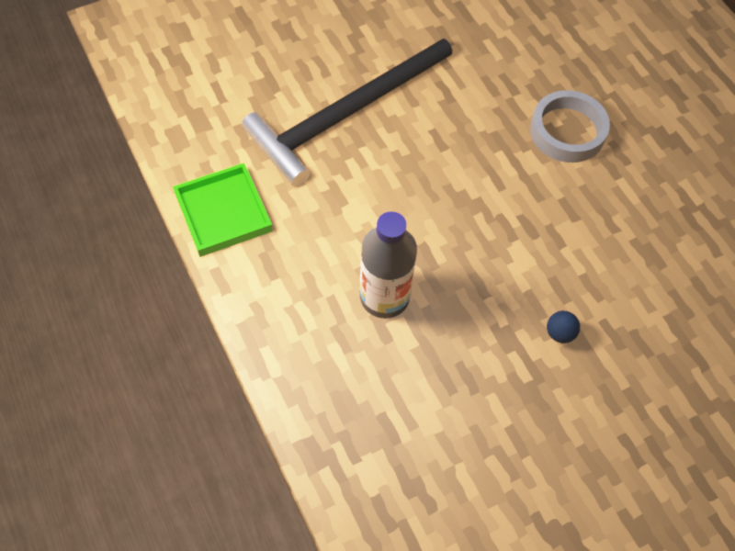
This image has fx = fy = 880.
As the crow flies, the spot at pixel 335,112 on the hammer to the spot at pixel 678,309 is 47.9 cm.
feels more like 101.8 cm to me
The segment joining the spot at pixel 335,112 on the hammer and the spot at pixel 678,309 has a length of 47.9 cm.
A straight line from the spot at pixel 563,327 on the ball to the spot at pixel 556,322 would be 1 cm long.
